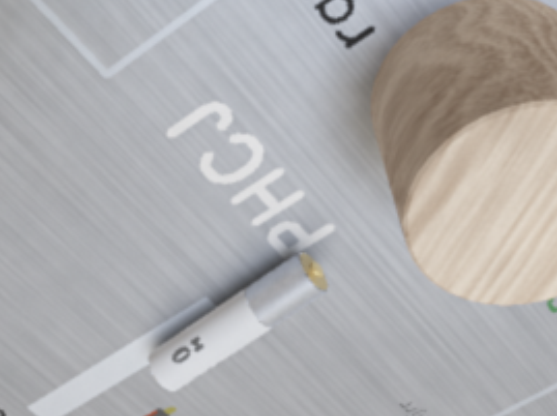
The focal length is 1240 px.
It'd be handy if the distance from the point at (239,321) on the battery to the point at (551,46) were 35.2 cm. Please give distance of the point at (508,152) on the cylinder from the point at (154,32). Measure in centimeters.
about 7.1 cm

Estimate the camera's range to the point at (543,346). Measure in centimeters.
about 29.5 cm

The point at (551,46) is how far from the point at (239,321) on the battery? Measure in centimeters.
about 8.9 cm

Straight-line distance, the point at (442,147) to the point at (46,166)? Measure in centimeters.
about 8.6 cm

